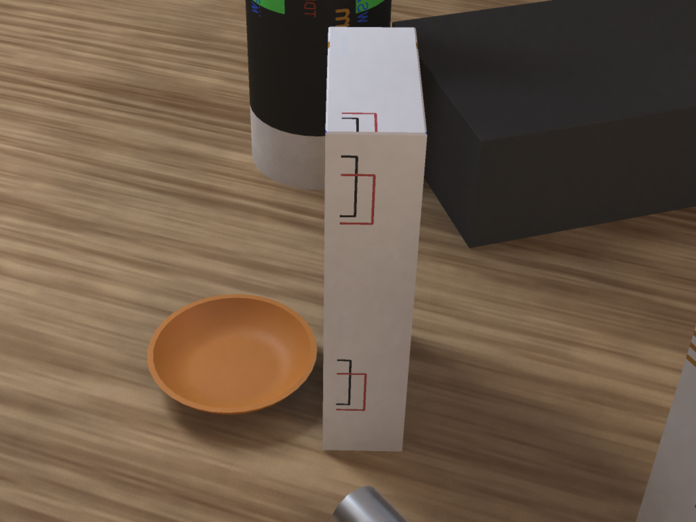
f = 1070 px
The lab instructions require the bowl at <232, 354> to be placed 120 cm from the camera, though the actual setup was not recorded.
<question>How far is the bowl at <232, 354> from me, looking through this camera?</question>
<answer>56.1 cm</answer>
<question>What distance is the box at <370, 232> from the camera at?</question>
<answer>43.3 cm</answer>
